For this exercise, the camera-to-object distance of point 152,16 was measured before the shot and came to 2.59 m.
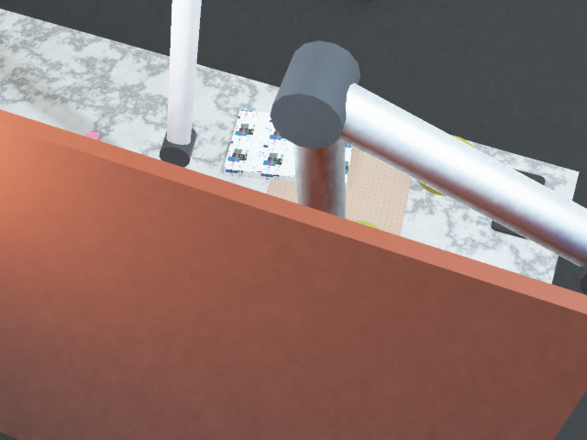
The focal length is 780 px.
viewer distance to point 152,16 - 2.59 m
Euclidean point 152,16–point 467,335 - 2.127 m
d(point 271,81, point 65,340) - 1.43 m
